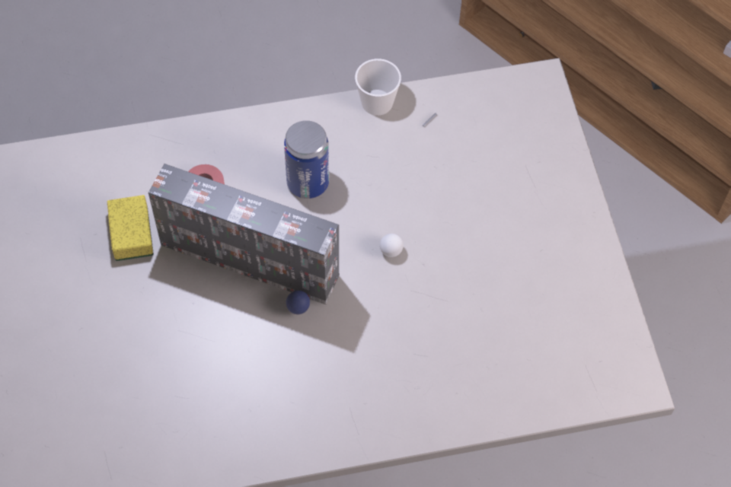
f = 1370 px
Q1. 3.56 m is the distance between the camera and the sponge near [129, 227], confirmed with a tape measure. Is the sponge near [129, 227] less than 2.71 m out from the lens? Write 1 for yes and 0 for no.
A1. 0

